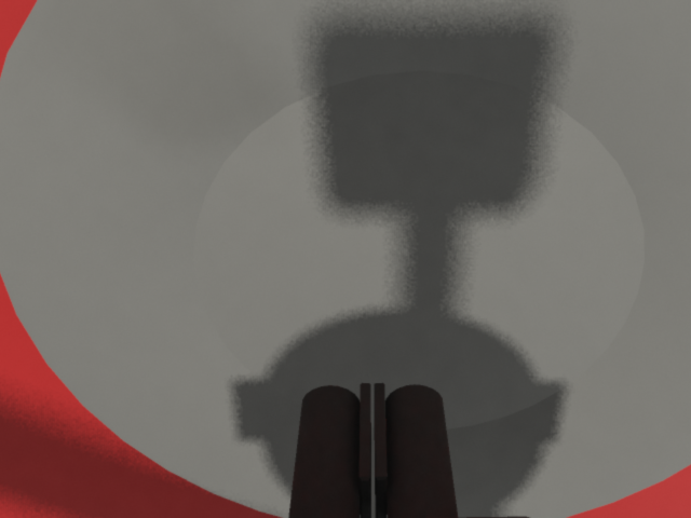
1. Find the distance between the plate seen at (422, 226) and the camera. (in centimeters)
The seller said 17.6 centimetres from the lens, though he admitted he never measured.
14.8
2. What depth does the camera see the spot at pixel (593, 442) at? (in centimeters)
18.2
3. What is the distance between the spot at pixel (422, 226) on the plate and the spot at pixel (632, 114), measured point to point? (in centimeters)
5.5
